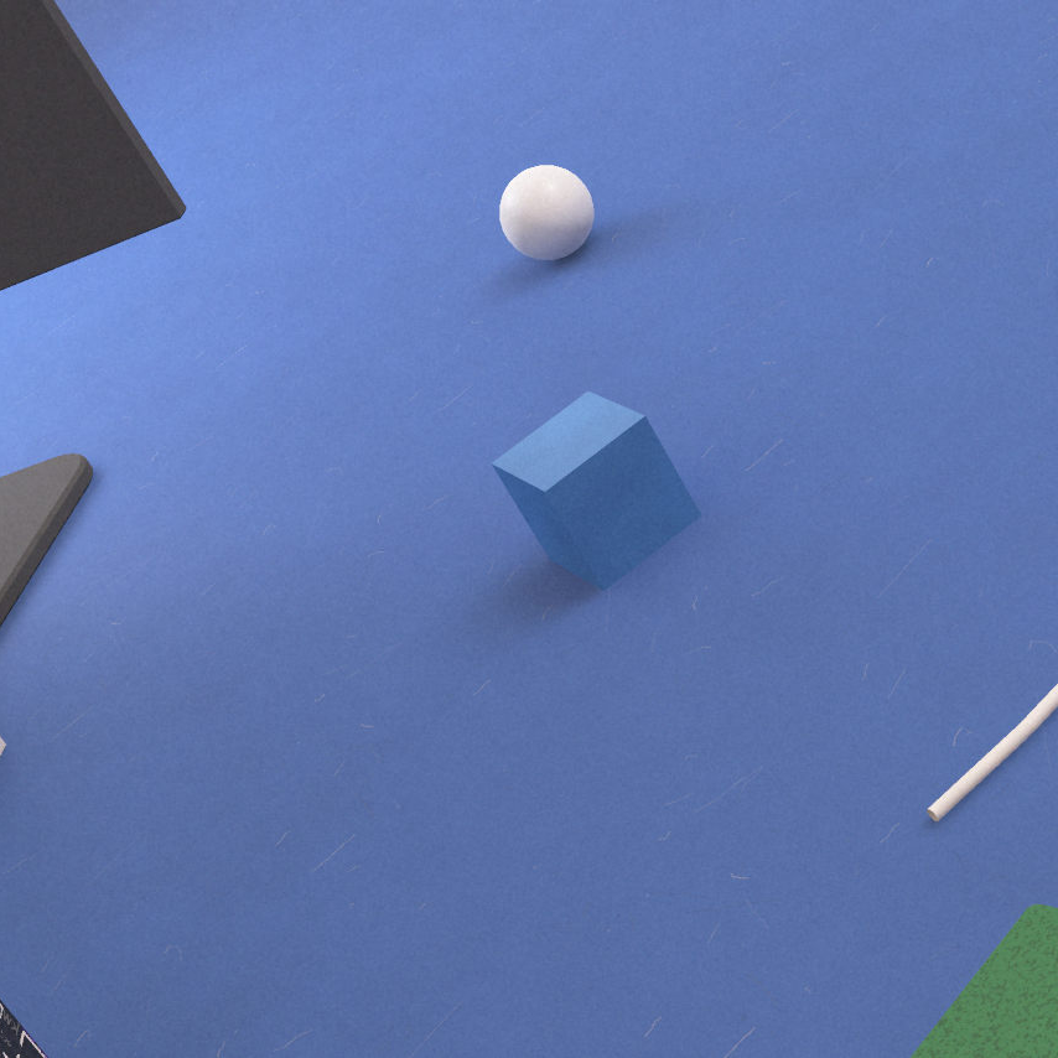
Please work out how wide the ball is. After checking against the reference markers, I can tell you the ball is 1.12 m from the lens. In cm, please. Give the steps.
Distance ~ 112.0 cm (from the question)
Endpoints: (499, 212), (592, 212)
Size in the image = 592 - 499 = 93 px
Focal length ~ 2500 px
True size = distance * size in the image / focal length = 112.0 * 93 / 2500 = 4.2 cm
